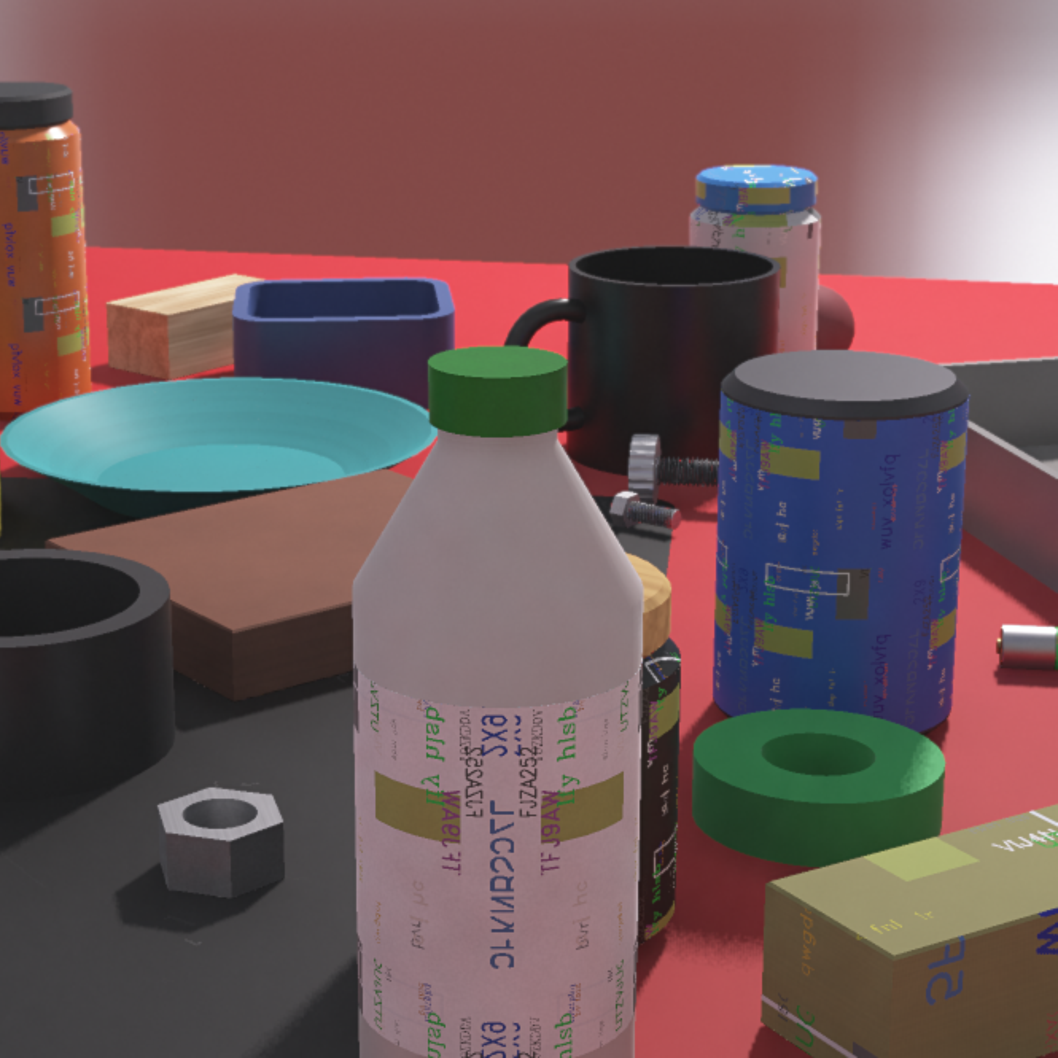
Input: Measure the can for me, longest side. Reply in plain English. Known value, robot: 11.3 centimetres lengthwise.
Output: 11.3 centimetres end to end.
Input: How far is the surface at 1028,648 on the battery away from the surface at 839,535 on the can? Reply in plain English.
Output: 11.9 centimetres
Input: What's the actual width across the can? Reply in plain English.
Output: 7.2 centimetres wide.
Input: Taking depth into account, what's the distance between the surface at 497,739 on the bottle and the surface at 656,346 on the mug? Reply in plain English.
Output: Straight line: 52.8 centimetres.
